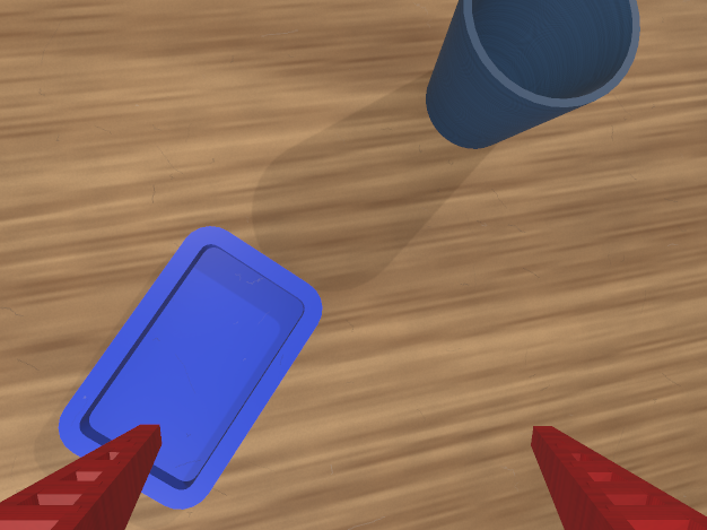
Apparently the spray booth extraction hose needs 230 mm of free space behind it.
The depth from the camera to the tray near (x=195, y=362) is 225 mm.
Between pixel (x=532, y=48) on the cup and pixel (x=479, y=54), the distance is 75 mm.
